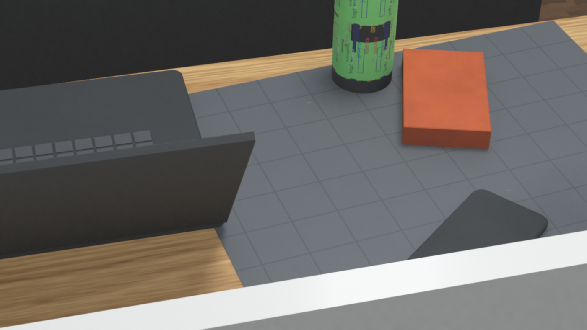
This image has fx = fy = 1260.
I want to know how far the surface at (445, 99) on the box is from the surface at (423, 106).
2.6 cm
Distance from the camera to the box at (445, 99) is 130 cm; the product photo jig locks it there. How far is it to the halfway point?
65 cm
